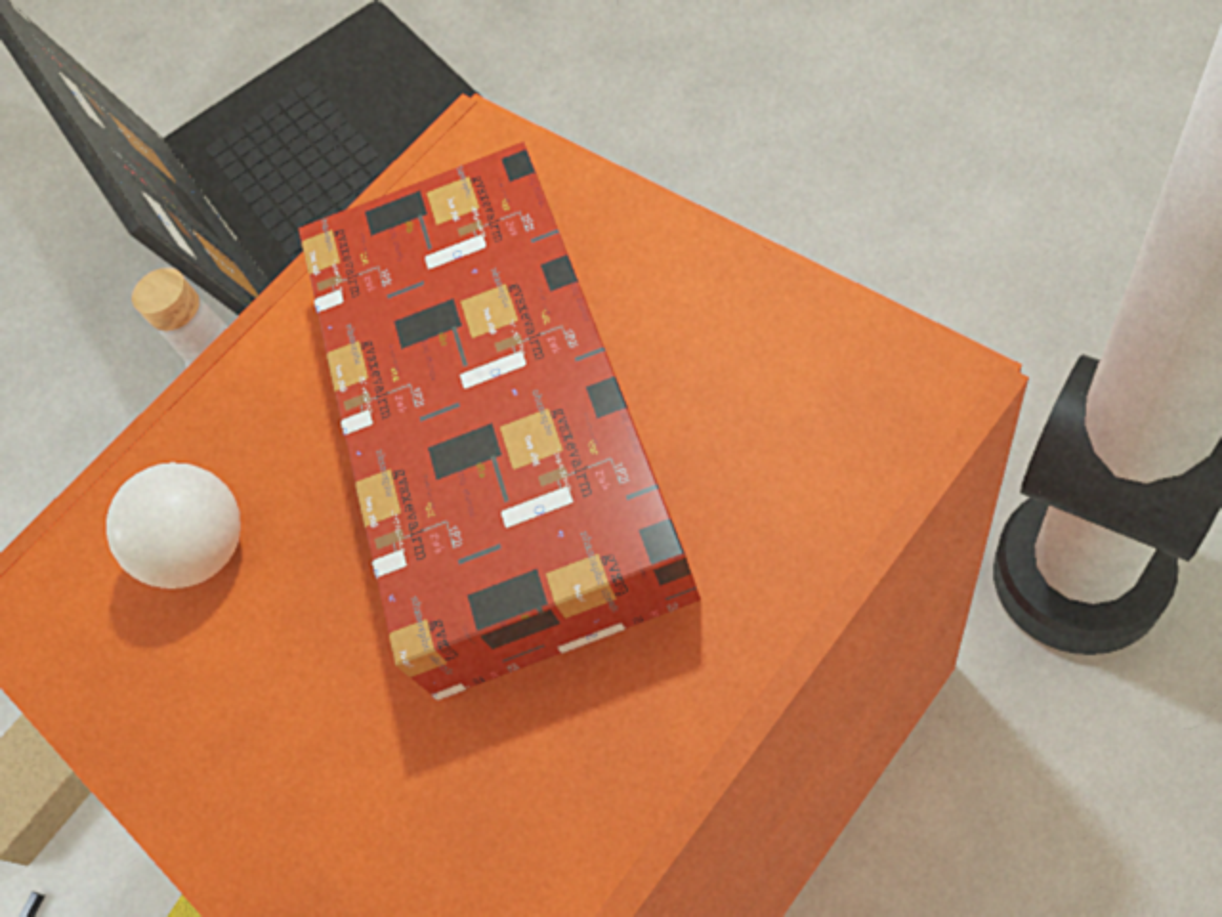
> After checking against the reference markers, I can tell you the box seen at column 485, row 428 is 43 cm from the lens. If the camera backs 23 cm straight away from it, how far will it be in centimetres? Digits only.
66
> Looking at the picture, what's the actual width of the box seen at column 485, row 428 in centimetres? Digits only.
10.9
